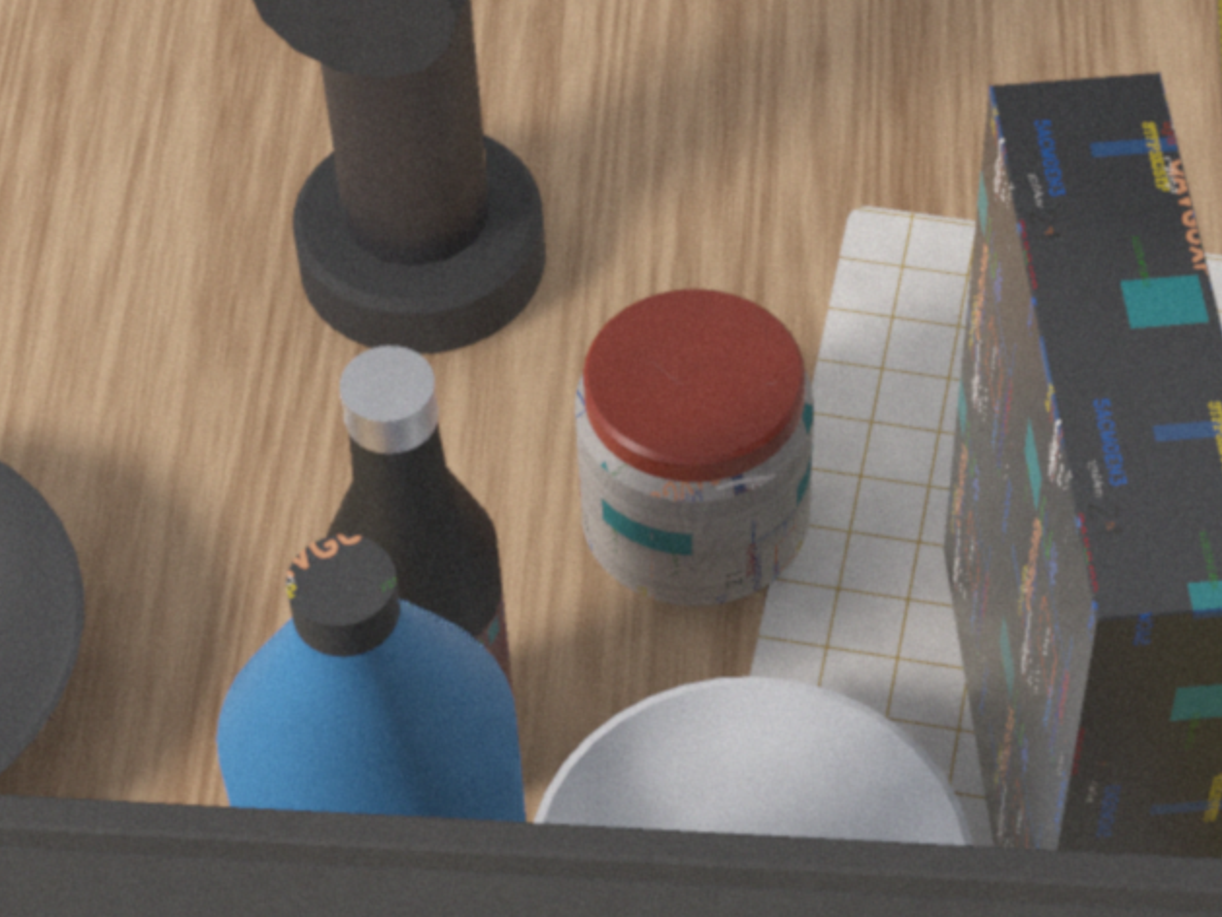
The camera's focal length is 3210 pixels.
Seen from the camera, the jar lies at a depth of 1.17 m.
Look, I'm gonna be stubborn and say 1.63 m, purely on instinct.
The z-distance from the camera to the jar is 1.17 m.
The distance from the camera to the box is 0.94 m.
